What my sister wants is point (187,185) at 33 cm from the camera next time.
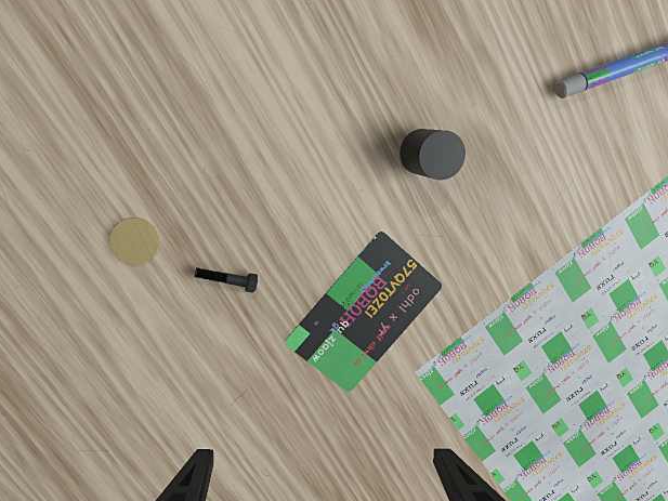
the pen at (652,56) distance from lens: 33 cm
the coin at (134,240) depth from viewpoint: 29 cm
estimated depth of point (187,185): 29 cm
